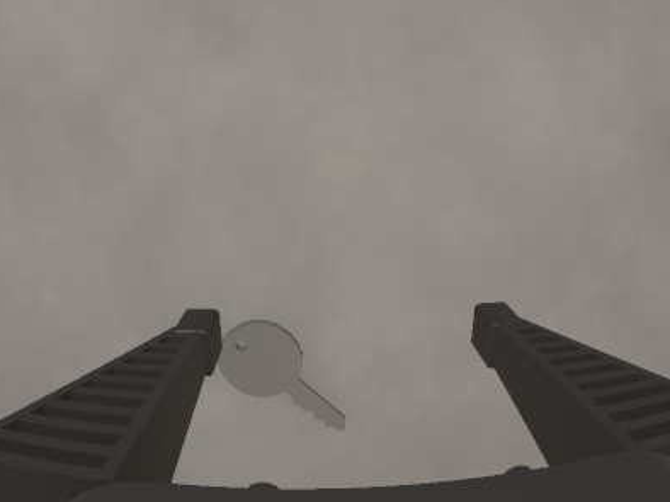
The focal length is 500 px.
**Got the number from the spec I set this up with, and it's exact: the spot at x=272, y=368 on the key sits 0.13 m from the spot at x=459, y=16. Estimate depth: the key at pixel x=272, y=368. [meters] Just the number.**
0.167

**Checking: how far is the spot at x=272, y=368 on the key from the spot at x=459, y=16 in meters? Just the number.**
0.13

